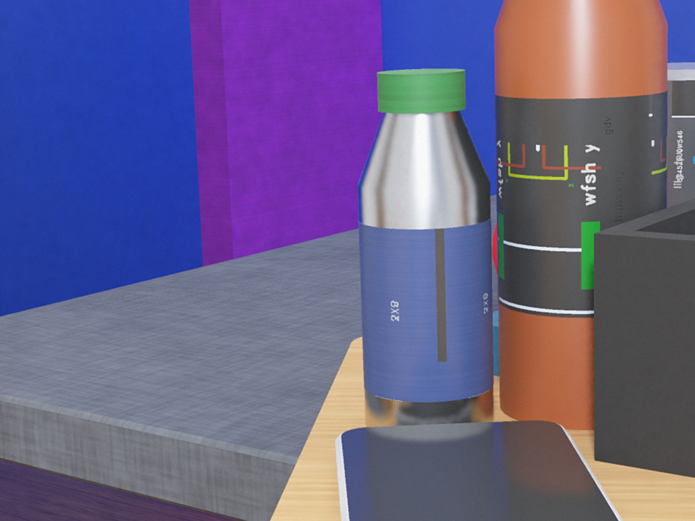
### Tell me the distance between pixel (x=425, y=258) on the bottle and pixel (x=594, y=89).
about 3 inches

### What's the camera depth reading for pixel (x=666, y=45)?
about 20 inches

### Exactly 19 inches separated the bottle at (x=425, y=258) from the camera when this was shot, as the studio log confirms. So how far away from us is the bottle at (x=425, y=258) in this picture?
19 inches

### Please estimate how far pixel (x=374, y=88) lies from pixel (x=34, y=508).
about 49 inches

